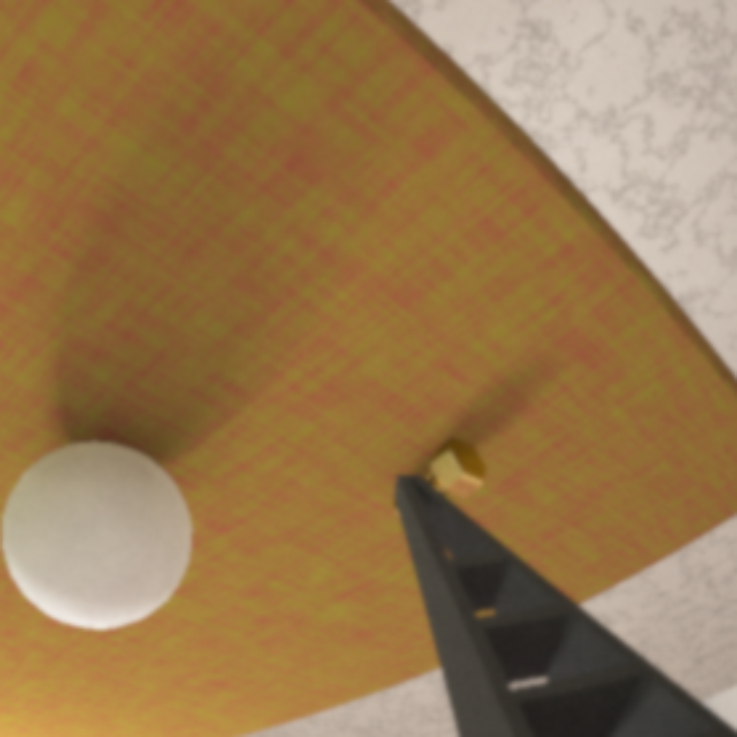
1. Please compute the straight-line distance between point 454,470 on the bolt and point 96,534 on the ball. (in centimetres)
12.4 cm
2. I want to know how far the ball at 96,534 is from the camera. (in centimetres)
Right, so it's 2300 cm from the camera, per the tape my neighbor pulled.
That 2300 cm doesn't fit this picture. I'd estimate 21.5 cm.
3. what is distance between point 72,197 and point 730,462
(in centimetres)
29.8 cm
